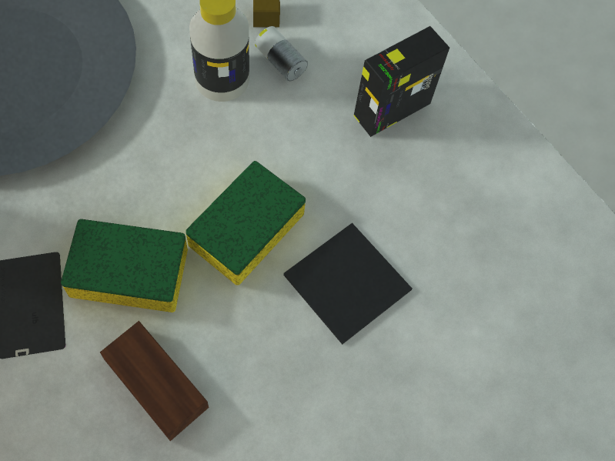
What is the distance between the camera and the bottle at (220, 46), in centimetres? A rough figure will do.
70 centimeters
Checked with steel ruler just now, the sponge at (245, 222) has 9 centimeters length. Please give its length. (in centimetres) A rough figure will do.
9 centimeters
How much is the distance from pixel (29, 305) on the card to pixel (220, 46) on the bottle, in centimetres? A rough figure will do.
26 centimeters
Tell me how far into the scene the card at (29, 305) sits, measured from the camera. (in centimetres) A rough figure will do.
66 centimeters
